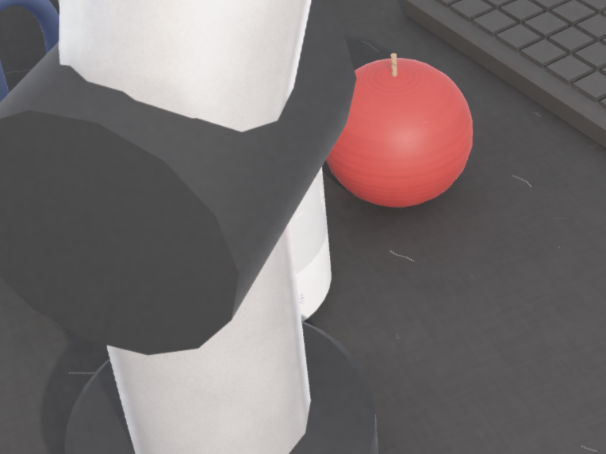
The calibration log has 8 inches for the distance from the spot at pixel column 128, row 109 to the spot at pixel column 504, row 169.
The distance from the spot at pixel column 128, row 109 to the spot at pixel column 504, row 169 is 8 inches.
